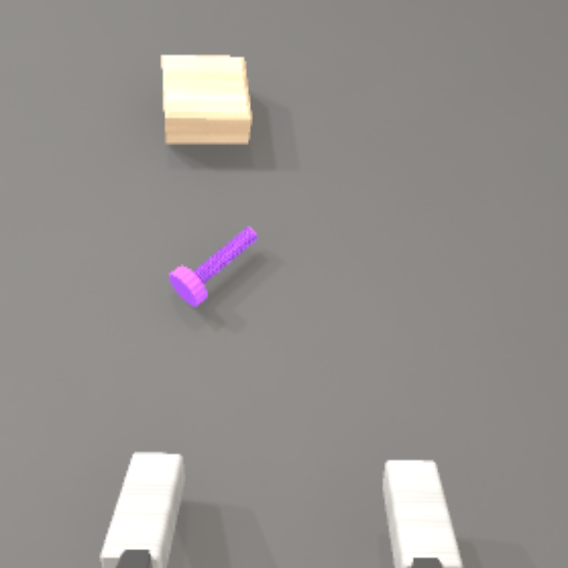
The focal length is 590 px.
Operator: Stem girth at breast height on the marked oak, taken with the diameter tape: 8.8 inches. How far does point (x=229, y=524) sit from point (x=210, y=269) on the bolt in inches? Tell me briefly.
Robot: The vector from point (x=210, y=269) on the bolt to point (x=229, y=524) has a length of 2.2 inches.
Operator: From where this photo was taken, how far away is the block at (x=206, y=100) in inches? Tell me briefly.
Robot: Seen from the camera, the block at (x=206, y=100) lies at a depth of 6 inches.
